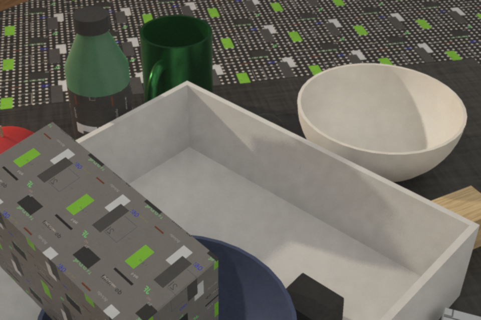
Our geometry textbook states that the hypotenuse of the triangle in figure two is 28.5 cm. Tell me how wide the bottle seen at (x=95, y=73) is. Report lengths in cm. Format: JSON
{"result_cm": 5.4}
